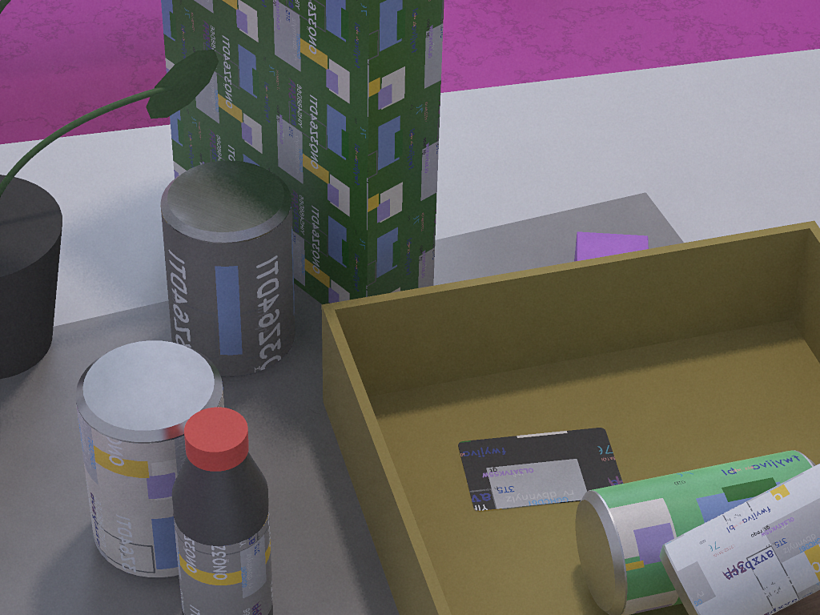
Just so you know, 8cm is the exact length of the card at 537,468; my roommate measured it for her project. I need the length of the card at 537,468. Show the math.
True size ≈ 8.0 cm (your figure)
No estimate is needed, so the answer is 8.0 cm.
